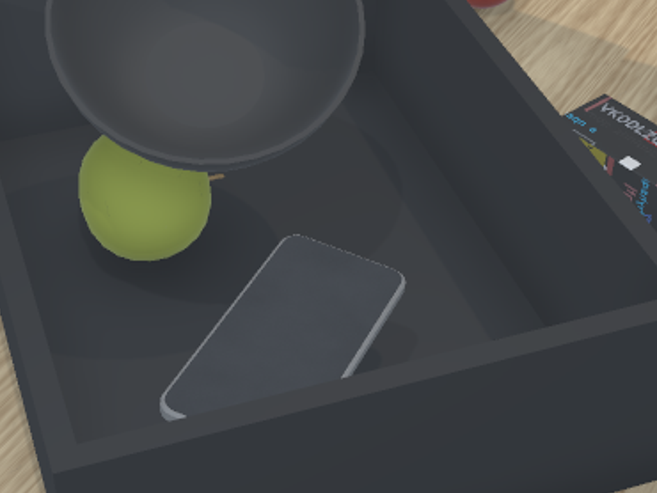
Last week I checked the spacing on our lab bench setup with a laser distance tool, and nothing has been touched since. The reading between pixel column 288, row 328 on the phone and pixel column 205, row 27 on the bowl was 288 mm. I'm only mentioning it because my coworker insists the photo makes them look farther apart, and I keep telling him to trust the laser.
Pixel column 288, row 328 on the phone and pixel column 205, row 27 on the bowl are 288 mm apart.
